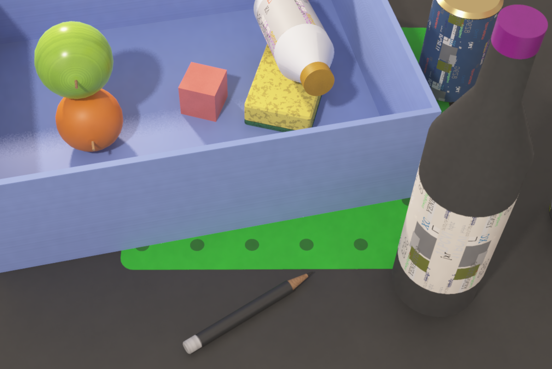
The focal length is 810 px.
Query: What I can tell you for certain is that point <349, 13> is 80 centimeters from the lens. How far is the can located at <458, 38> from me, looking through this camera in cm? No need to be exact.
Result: 71 centimeters
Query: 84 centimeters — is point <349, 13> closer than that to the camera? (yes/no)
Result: Yes
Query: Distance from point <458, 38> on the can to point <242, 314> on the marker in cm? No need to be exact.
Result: 30 centimeters
